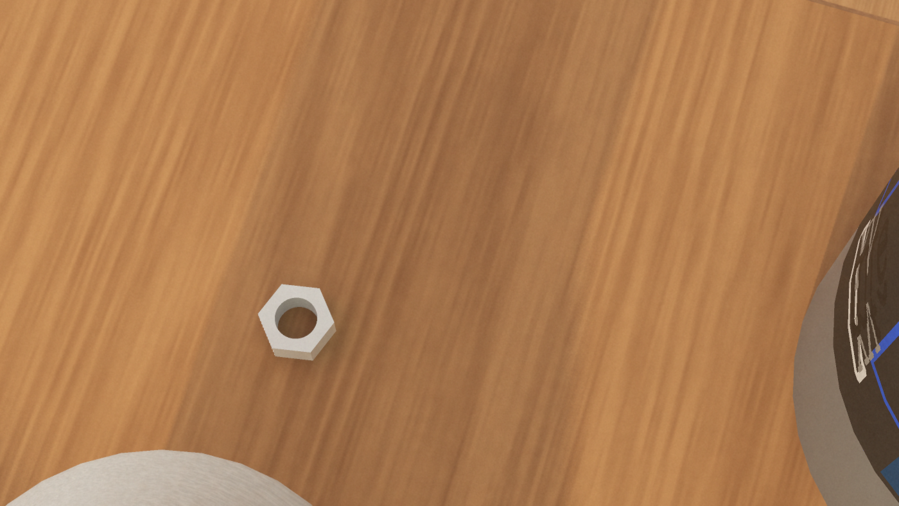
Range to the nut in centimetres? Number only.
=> 36.2
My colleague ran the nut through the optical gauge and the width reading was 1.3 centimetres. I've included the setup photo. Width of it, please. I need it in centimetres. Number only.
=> 1.3
